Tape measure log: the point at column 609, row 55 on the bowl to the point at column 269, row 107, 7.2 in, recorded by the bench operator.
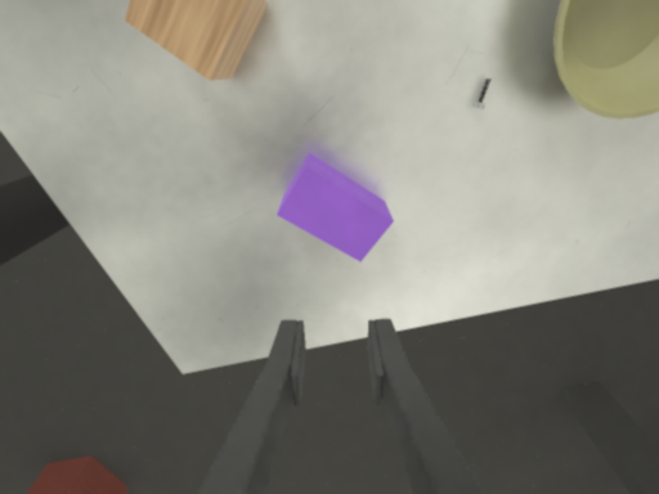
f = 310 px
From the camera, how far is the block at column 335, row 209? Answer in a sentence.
The distance between the lens and the block at column 335, row 209 is 6.8 in.
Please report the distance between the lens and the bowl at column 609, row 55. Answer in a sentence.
Along the camera's viewing axis, the bowl at column 609, row 55 is 6.4 in out.
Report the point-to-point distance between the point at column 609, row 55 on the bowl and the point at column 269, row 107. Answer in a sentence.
Between the point at column 609, row 55 on the bowl and the point at column 269, row 107, the distance is 7.2 in.
